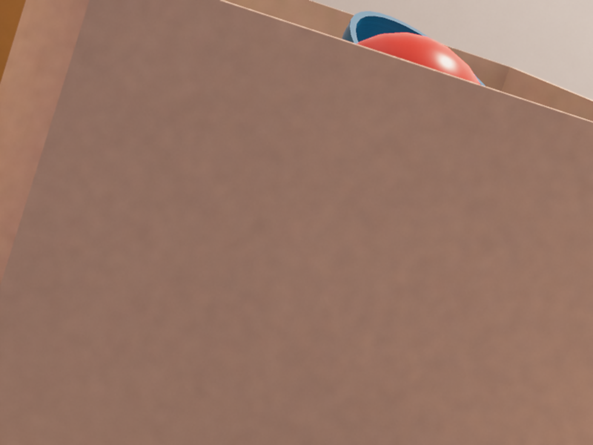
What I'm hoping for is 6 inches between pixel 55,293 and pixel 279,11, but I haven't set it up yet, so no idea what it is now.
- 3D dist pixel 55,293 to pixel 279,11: 16 inches
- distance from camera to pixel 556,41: 136 inches
